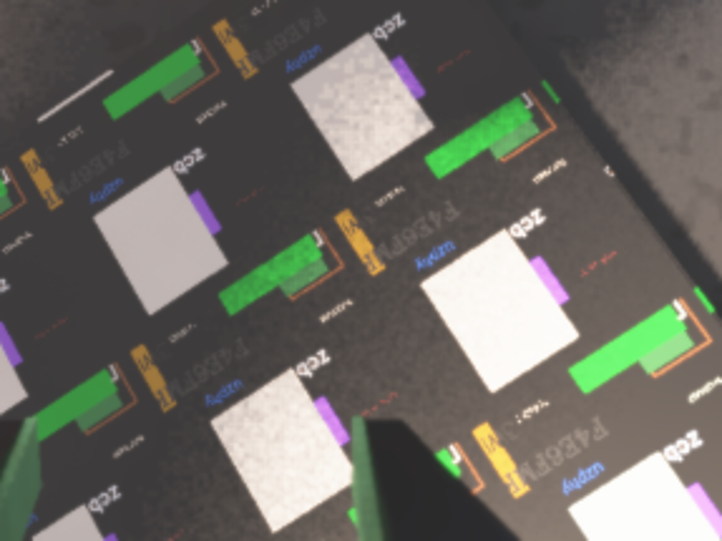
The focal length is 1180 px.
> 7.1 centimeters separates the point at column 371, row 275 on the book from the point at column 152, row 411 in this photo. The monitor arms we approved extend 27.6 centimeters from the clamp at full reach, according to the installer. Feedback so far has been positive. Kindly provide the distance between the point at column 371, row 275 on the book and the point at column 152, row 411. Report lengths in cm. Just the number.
7.1
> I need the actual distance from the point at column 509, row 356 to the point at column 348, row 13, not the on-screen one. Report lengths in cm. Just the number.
10.6
